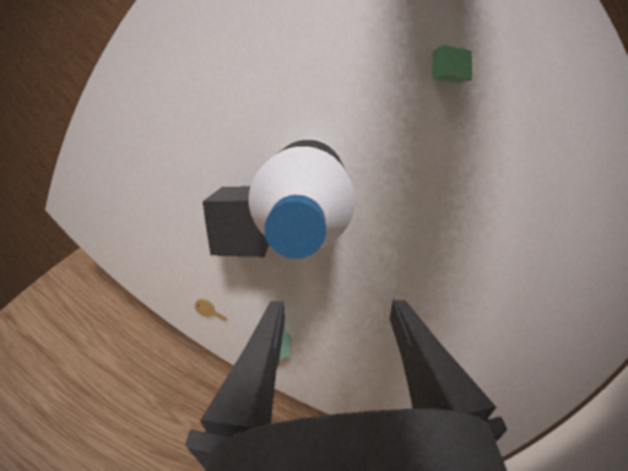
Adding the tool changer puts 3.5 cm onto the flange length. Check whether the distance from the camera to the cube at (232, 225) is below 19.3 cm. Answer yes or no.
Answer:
no
